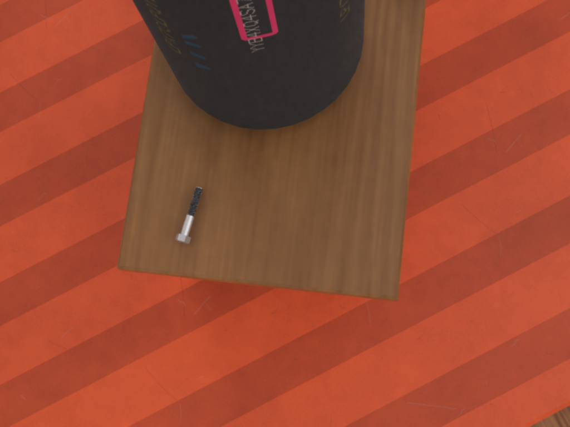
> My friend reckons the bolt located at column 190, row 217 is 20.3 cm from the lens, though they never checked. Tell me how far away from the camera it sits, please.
About 29.3 cm
